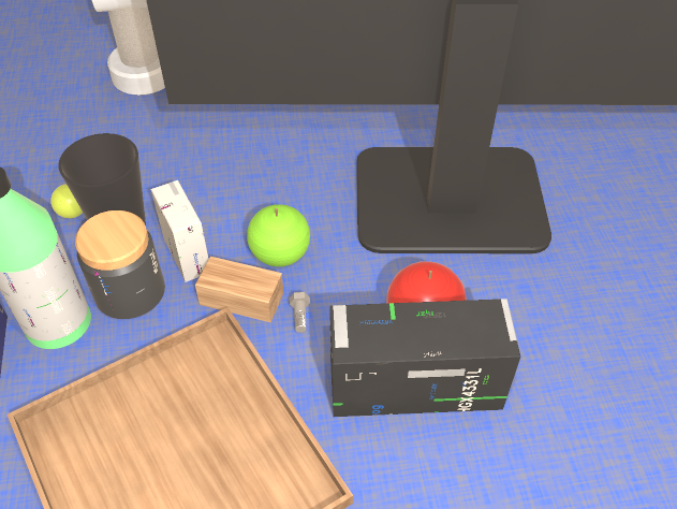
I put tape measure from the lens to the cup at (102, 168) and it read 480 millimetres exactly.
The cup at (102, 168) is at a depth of 480 millimetres.
